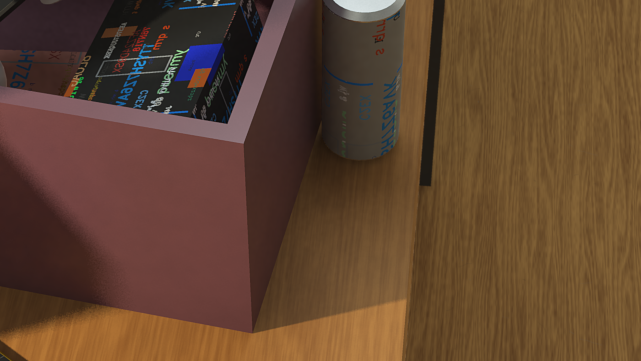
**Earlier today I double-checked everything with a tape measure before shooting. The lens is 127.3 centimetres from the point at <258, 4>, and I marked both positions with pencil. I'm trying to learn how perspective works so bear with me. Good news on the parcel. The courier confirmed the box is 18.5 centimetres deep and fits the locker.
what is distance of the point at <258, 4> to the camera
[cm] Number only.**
127.3

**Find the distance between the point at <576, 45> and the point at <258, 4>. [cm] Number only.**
119.8

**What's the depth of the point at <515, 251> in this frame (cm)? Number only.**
213

